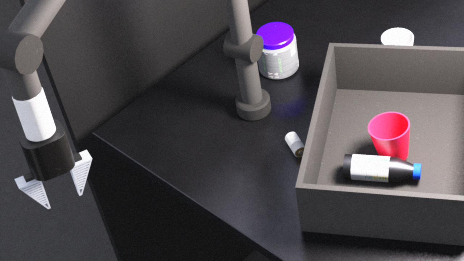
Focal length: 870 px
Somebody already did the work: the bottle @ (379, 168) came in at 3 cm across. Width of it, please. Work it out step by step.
Actual size = 3.0 cm (your figure)
There's nothing to calculate: the width is 3.0 cm.
